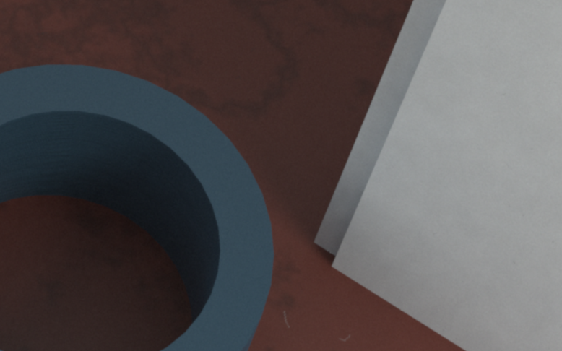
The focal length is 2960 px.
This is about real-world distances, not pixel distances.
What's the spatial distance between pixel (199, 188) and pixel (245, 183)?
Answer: 1.2 centimeters.
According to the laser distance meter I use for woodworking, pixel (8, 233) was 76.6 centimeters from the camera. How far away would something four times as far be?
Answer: 306.4 centimeters.
